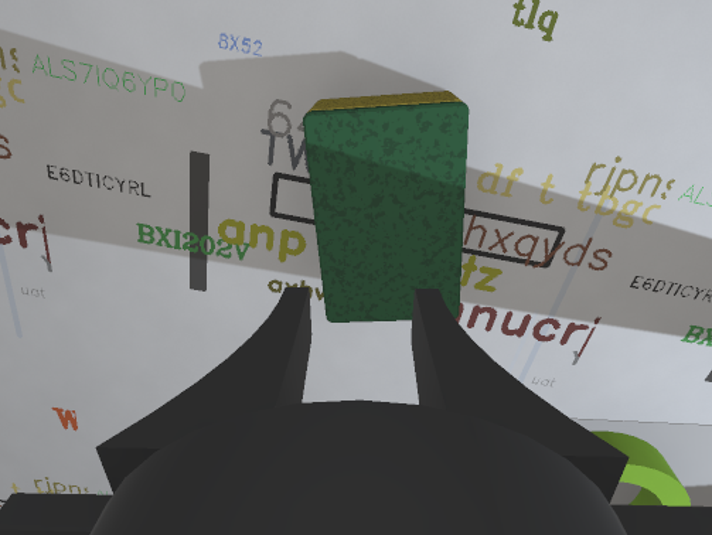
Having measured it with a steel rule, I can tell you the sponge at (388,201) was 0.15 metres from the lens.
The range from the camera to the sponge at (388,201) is 0.15 metres.
